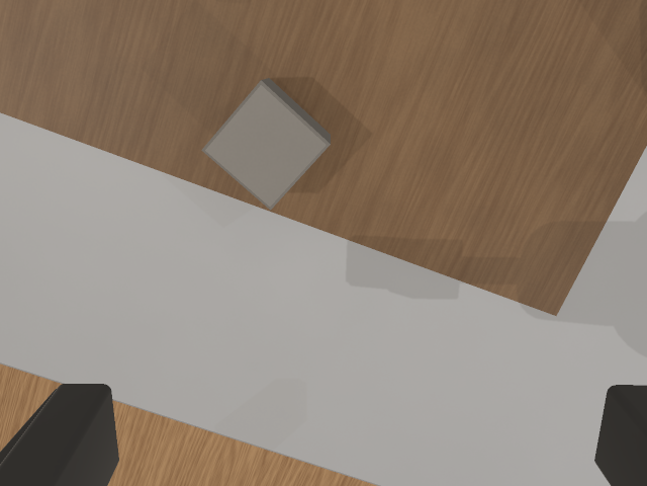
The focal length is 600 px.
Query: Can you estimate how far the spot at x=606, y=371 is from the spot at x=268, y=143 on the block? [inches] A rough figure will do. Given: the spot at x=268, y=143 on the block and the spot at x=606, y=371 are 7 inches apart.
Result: 7 inches
